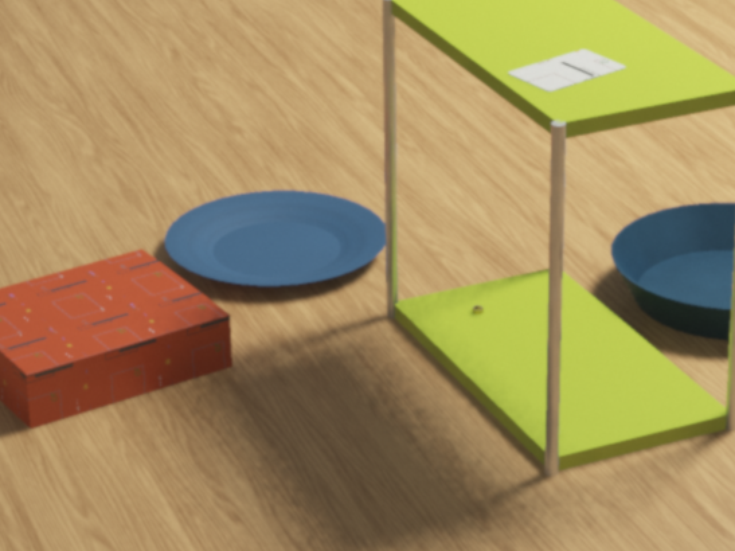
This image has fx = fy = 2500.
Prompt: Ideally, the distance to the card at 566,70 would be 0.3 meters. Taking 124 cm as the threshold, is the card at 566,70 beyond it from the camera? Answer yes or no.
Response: yes

